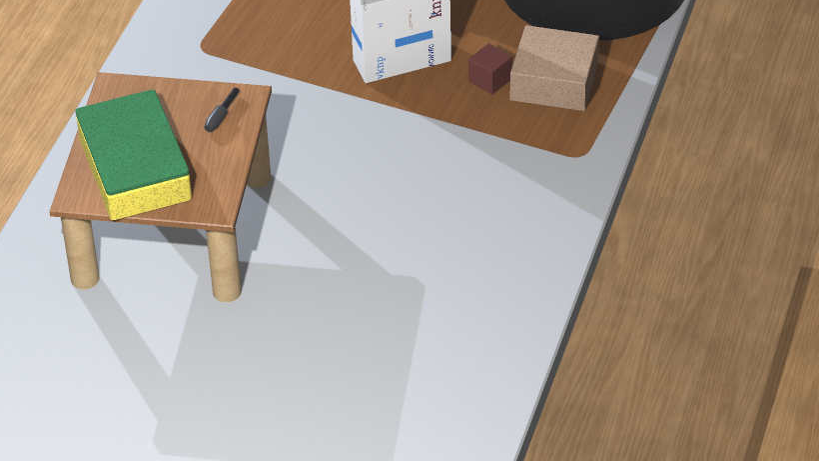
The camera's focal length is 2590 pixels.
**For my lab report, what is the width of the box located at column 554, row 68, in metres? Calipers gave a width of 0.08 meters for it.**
0.08 meters wide.

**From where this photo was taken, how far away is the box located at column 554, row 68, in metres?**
The depth is 2.55 meters.

